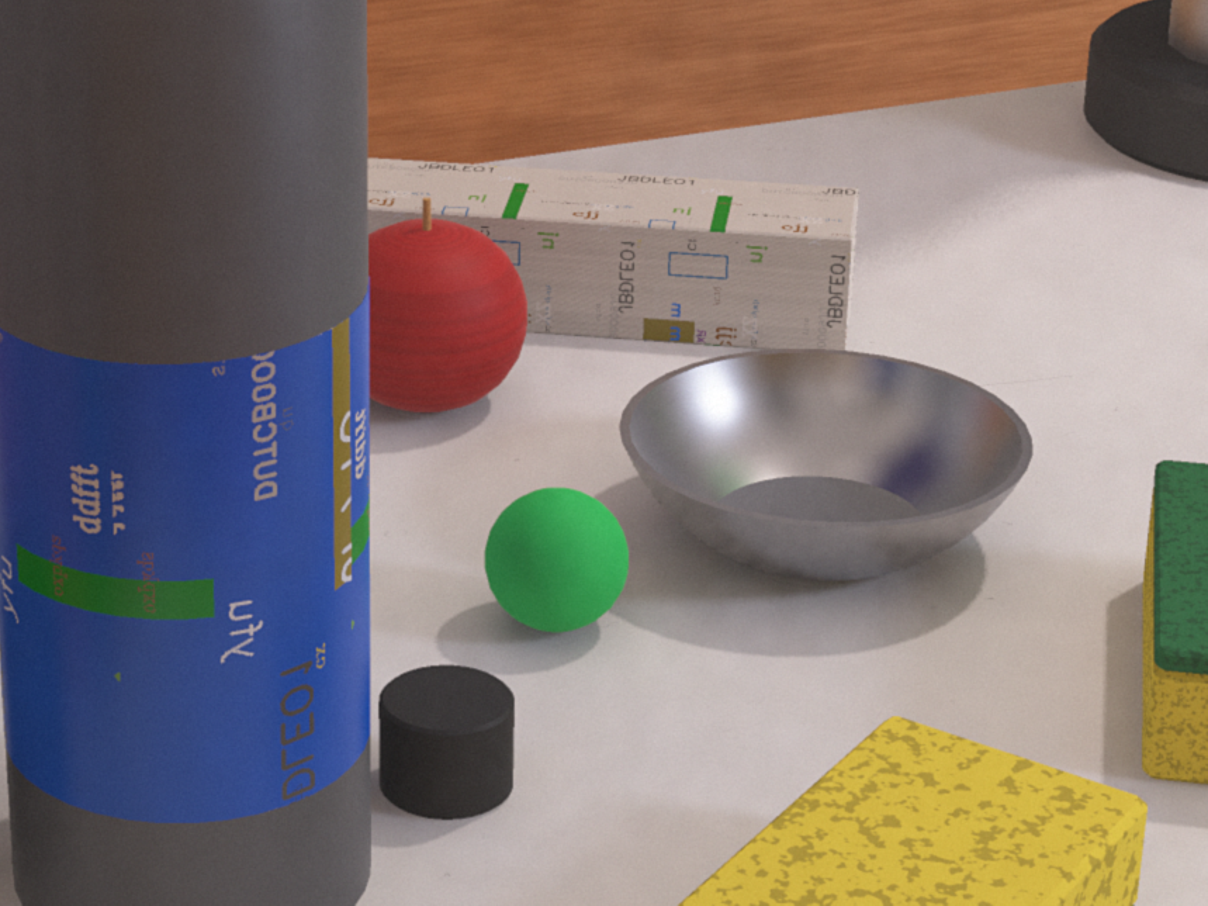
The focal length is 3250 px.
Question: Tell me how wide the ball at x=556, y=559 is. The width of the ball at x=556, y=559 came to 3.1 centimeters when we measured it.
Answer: 3.1 centimeters.

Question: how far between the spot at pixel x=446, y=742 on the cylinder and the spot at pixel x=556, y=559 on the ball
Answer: Roughly 7.2 centimeters.

